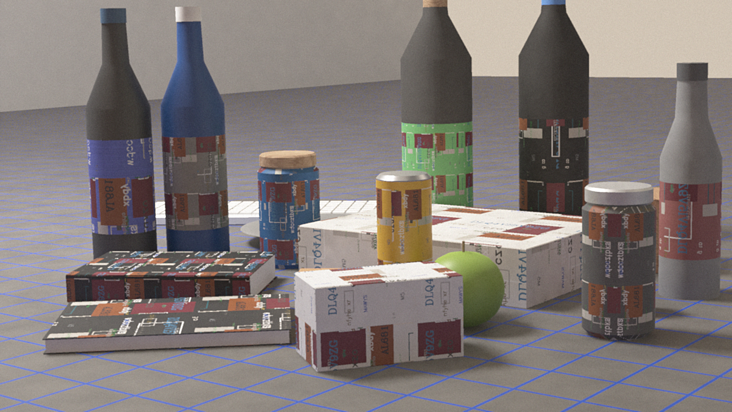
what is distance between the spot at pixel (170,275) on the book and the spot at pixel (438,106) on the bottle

414 mm

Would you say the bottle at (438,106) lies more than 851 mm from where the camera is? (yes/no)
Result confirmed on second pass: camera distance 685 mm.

no

